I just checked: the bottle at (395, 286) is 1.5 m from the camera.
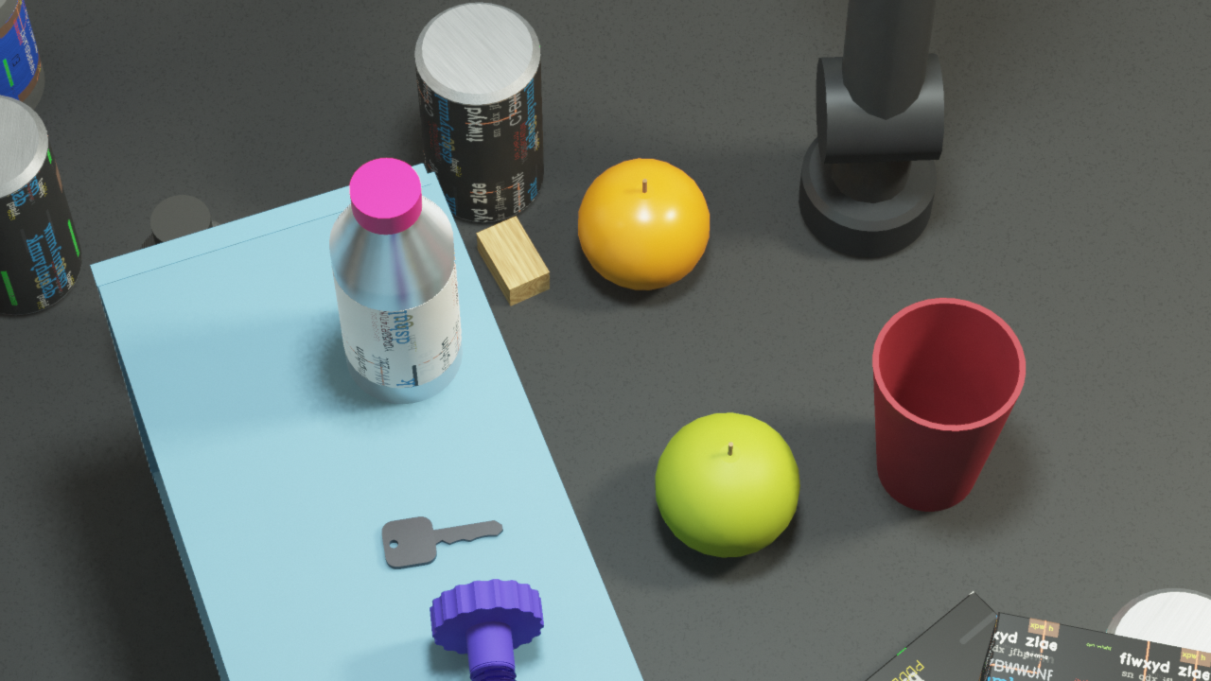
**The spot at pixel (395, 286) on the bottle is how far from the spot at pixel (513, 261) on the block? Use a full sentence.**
The straight-line distance between the spot at pixel (513, 261) on the block and the spot at pixel (395, 286) on the bottle is 0.42 m.

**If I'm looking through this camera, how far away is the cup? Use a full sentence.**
The camera sees the cup at a depth of 1.84 m.

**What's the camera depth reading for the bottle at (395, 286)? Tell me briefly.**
The camera depth at the bottle at (395, 286) is 1.5 m.

